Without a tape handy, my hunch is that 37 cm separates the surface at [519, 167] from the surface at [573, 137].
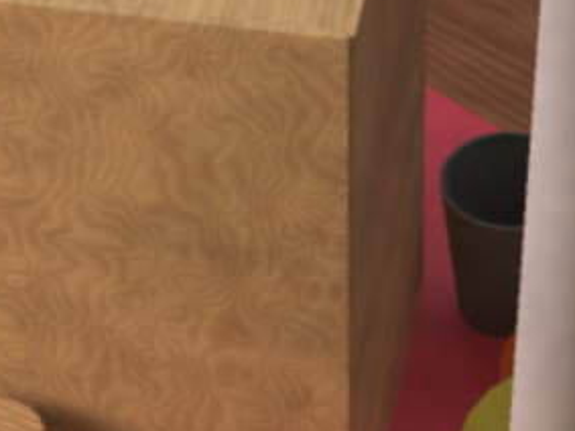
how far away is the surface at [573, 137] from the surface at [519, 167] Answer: 51 cm
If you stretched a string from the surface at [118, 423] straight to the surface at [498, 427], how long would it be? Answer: 24 cm
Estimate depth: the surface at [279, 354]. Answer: 255 cm
